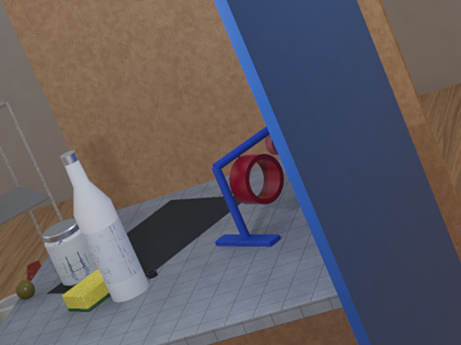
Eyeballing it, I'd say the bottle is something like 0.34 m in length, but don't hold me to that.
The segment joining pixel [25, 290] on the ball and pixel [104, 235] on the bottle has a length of 0.33 m.
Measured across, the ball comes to 0.04 m.
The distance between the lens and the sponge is 3.38 m.
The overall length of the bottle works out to 0.31 m.
